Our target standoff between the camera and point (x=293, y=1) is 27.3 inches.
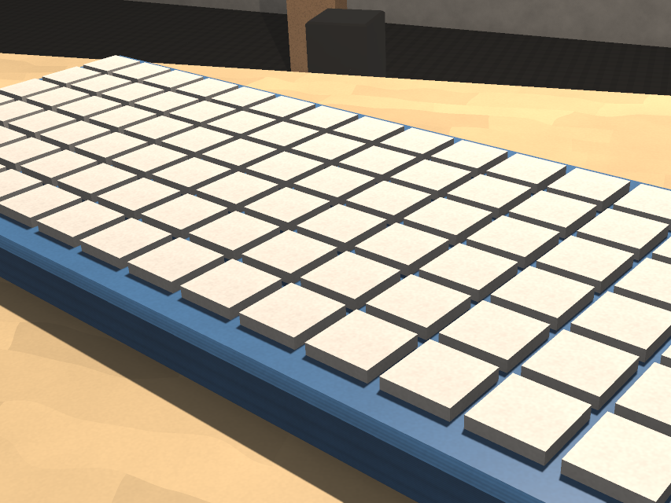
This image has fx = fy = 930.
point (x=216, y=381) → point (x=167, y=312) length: 0.8 inches.
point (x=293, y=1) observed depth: 92.6 inches.
